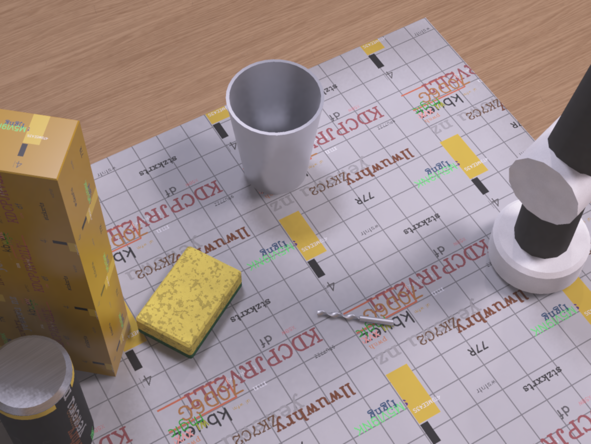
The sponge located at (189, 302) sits 94.9 cm from the camera.
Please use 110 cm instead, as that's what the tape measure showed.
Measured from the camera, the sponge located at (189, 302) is 110 cm away.
